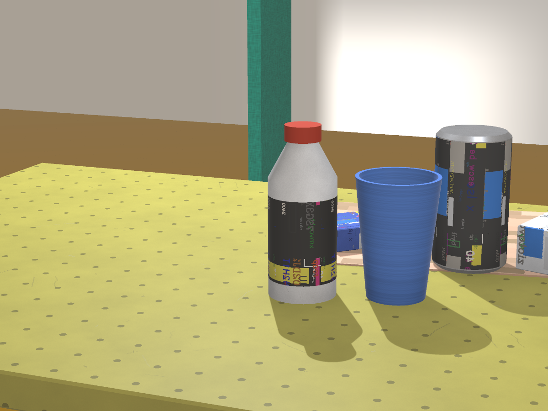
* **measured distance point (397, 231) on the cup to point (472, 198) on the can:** 4 inches
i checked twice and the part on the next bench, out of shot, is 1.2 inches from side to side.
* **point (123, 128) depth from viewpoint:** 236 inches
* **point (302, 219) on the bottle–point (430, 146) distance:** 183 inches
